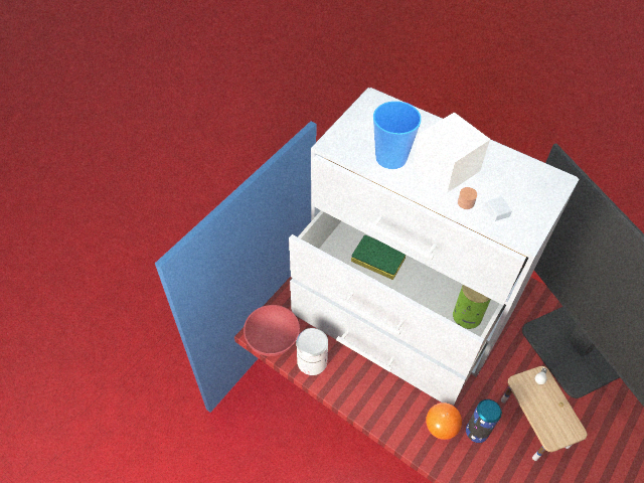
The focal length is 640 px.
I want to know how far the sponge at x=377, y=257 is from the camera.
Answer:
About 1.51 m.
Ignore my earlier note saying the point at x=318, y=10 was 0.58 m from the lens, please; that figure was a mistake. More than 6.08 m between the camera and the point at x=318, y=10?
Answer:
No
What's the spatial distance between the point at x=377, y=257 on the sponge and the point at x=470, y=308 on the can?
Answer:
That's roughly 0.26 m.
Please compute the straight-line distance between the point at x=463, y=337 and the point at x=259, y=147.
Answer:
Close to 2.08 m.
